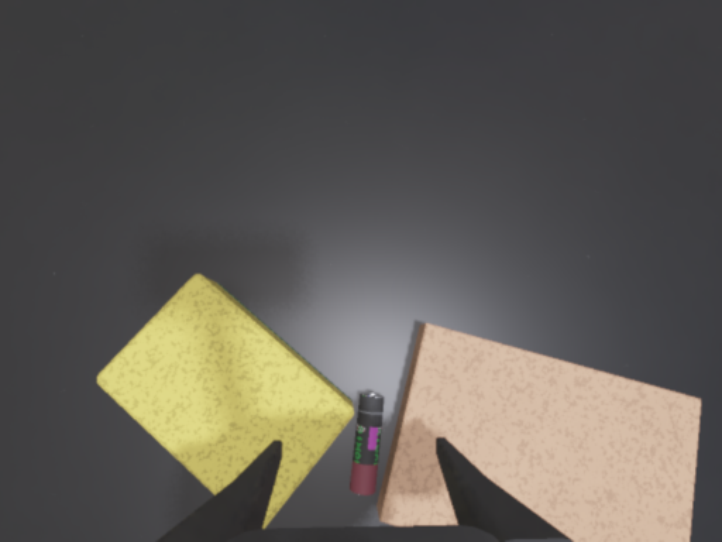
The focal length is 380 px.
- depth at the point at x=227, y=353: 19.1 centimetres
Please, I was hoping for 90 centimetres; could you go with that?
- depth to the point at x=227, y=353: 19.1 centimetres
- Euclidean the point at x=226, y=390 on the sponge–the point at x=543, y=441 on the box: 16.8 centimetres
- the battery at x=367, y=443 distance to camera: 20.3 centimetres
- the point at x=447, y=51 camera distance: 27 centimetres
